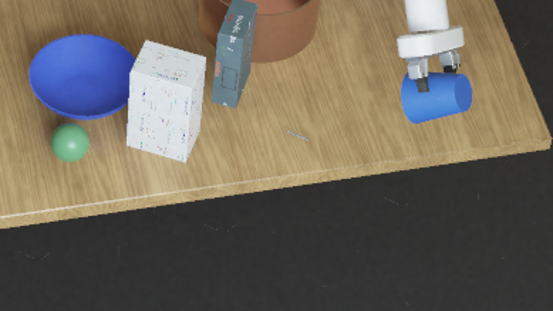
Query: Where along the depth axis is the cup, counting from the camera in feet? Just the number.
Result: 12
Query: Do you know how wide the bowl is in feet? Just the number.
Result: 0.5
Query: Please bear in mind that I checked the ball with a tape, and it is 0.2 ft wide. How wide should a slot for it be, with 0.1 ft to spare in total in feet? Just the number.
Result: 0.3
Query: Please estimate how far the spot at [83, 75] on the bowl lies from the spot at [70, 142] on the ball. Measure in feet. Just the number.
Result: 0.6
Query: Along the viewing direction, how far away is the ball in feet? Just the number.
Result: 12.8
